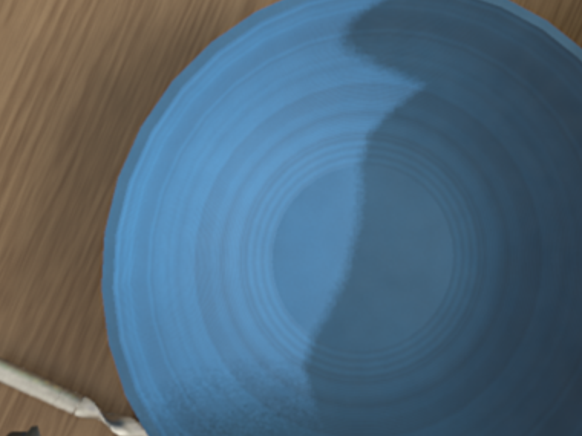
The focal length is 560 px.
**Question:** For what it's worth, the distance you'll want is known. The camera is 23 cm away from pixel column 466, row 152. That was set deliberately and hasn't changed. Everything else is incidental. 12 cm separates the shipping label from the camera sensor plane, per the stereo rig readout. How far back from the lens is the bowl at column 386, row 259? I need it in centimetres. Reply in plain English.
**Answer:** The depth is 24 cm.

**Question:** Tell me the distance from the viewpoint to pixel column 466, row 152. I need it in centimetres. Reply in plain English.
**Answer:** That's 23 cm.

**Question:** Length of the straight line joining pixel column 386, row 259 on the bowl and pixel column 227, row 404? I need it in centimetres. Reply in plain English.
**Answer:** I get 9 cm.

